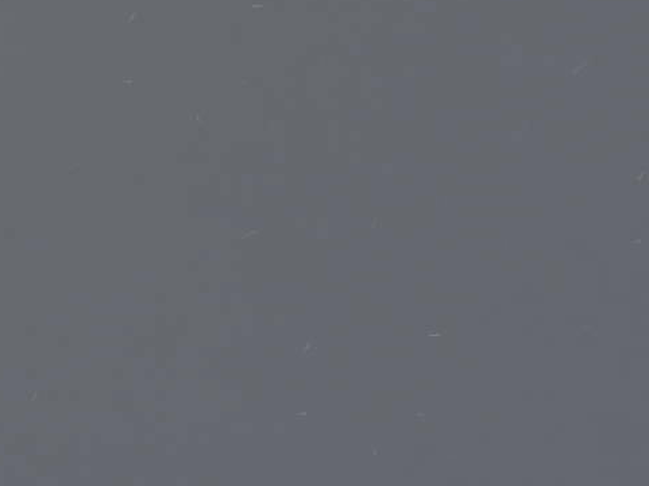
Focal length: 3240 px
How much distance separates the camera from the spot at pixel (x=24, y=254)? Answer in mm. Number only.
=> 492
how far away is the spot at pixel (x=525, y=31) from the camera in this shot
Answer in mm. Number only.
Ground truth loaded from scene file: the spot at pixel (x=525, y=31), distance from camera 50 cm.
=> 500
